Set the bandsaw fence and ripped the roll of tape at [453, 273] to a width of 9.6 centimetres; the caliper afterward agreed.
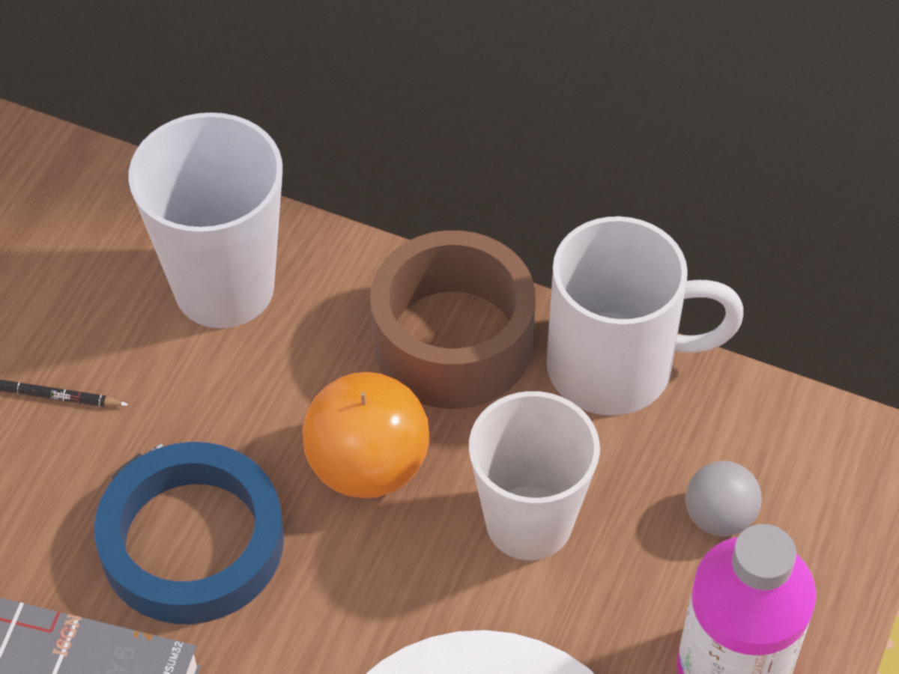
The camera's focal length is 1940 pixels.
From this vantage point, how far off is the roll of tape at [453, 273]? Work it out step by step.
Physical span = 9.6 cm (as stated)
Edges: (371, 319), (534, 319)
Apparent span = 534 - 371 = 163 px
Distance = focal length * physical span / apparent span = 1940 * 9.6 / 163 = 114.3 cm
